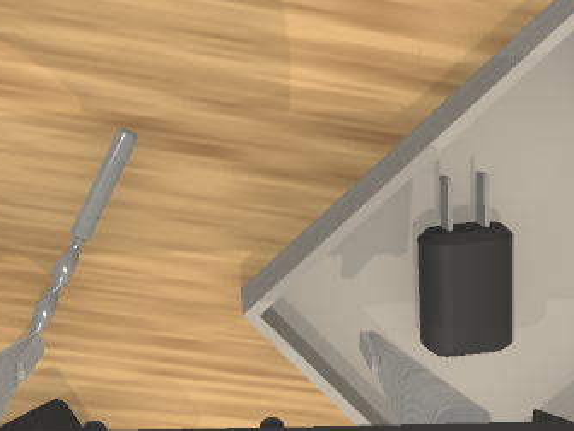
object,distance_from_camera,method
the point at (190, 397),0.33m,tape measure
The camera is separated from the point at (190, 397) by 0.33m.
